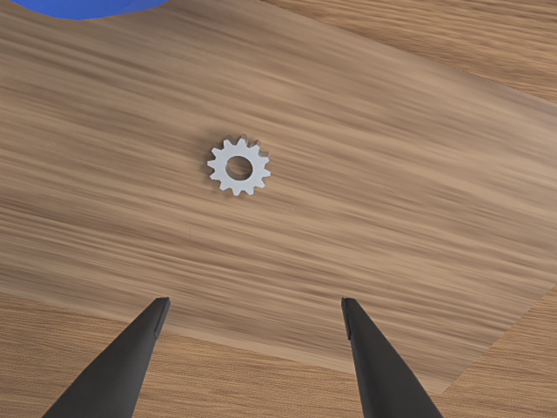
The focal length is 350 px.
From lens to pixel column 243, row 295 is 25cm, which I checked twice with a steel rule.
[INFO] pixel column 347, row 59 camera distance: 16.1cm
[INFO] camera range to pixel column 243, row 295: 25cm
